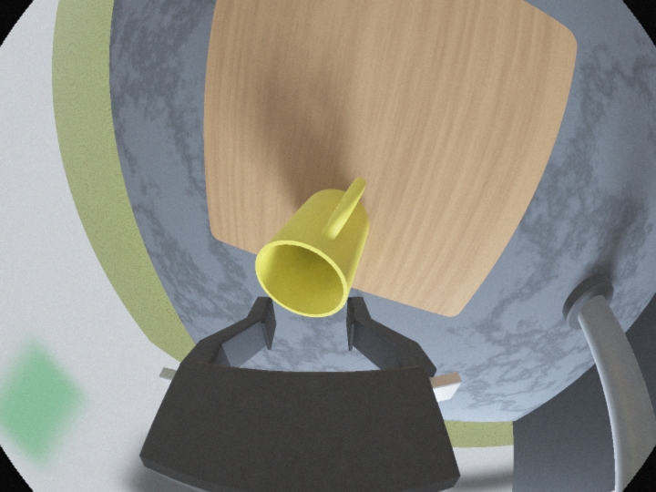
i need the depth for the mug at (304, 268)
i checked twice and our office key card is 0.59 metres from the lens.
The mug at (304, 268) is at a depth of 0.23 metres.
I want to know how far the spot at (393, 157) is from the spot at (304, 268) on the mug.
The Euclidean distance from the spot at (304, 268) on the mug to the spot at (393, 157) measures 0.133 metres.
